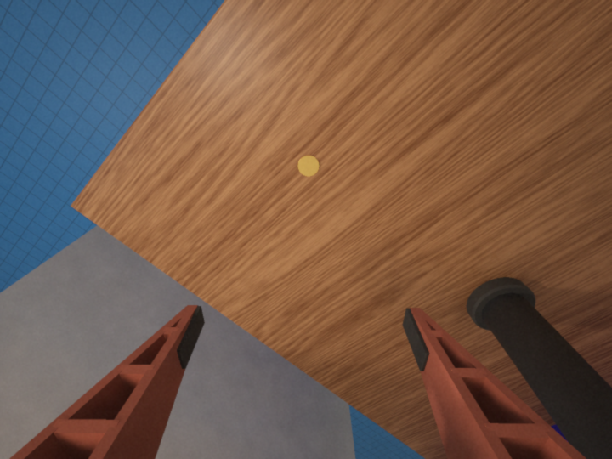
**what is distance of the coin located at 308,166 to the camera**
0.346 m.

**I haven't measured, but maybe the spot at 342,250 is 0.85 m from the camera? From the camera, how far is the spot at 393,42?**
0.289 m.

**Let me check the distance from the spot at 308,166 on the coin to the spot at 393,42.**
0.152 m.

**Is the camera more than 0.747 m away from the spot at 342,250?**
No.

